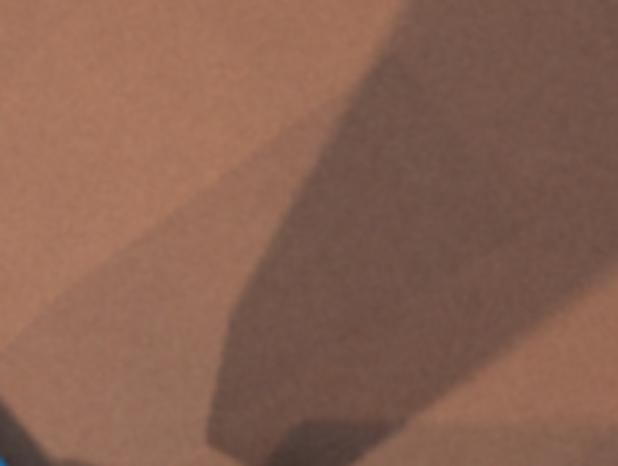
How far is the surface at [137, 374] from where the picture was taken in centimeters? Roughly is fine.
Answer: I'd say 13 cm.
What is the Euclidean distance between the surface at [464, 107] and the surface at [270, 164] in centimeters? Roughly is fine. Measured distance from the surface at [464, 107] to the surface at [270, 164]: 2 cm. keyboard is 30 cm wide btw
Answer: 2 cm, going by the figure you gave.
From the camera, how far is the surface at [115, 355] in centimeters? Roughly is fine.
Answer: The camera is 12 cm from the surface at [115, 355].
